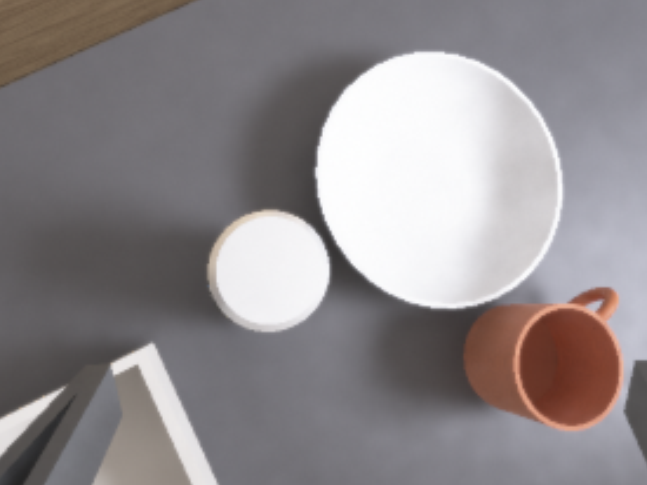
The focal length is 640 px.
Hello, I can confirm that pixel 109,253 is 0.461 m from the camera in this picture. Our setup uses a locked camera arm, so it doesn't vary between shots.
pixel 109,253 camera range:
0.461 m.
